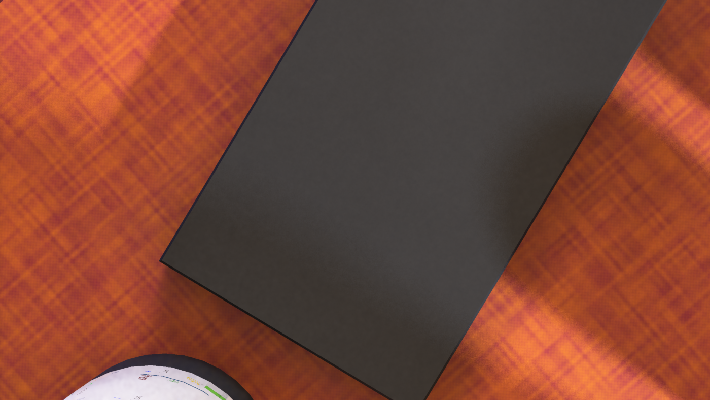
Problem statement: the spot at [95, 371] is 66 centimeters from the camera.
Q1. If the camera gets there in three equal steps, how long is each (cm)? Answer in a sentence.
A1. It works out to 22 centimeters.

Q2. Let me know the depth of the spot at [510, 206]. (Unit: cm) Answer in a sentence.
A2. Relative to the camera, the spot at [510, 206] sits at a depth of 63 centimeters.

